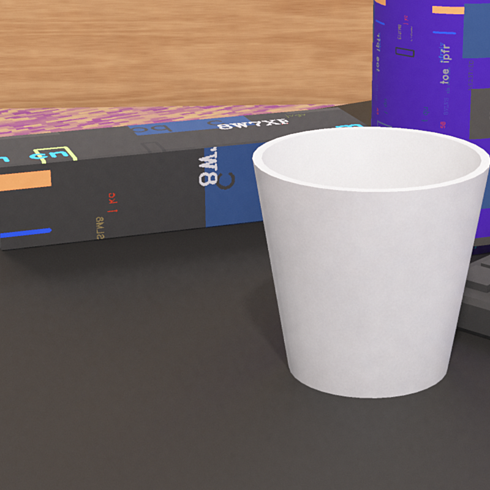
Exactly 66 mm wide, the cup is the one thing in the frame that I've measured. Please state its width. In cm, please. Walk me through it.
Actual size = 6.6 cm (from the question)
There's nothing to calculate: the width is 6.6 cm.
